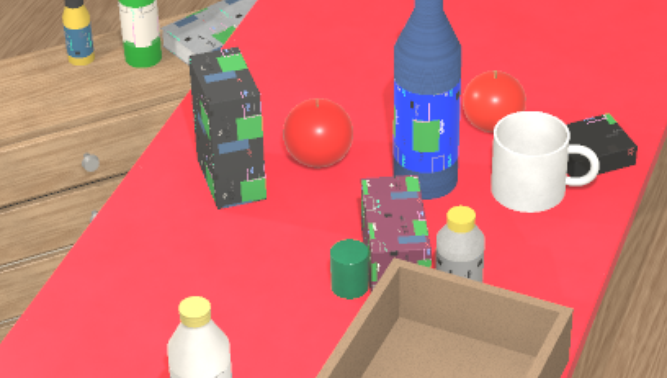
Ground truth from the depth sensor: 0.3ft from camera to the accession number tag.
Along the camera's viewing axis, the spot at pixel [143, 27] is 9.4ft out.
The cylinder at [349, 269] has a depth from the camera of 6.4ft.
